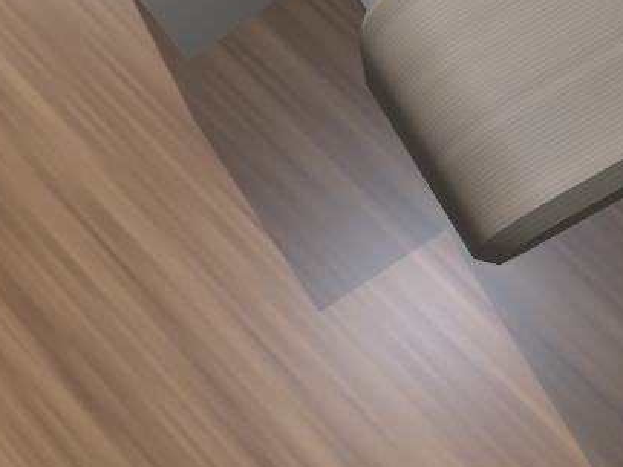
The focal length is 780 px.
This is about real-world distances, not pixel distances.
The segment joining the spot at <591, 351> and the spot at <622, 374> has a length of 0.6 cm.
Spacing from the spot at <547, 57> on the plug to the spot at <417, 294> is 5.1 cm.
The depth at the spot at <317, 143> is 14.7 cm.
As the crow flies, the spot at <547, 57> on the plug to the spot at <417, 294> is 5.1 cm.
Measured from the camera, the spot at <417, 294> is 14 cm away.
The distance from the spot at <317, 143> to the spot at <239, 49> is 2.4 cm.
